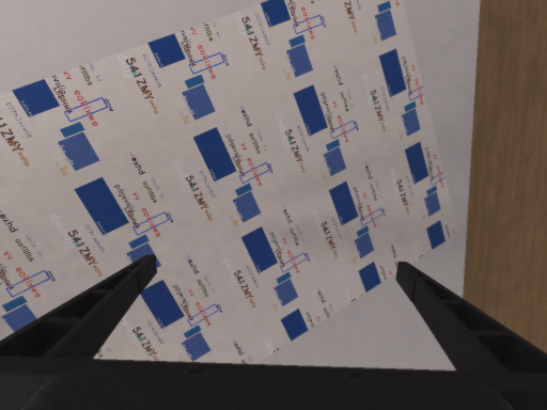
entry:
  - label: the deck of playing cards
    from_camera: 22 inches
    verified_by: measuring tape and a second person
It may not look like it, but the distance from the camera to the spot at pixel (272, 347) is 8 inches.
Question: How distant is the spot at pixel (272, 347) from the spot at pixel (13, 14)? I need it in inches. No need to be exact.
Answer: Straight line: 8 inches.

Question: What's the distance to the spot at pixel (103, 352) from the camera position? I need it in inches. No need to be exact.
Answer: The camera is 7 inches from the spot at pixel (103, 352).

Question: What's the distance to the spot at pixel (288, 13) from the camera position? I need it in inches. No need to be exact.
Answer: It's 7 inches away.

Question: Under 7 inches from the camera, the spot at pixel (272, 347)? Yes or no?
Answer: No

